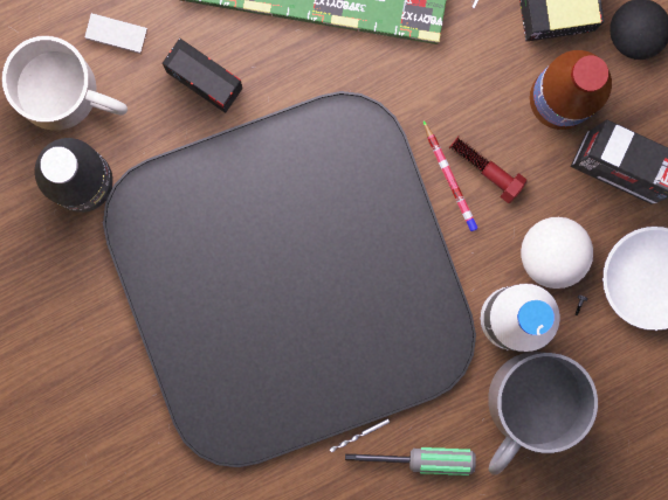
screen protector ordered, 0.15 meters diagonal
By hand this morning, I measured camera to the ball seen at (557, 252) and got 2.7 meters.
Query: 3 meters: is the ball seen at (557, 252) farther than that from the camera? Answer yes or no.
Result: no
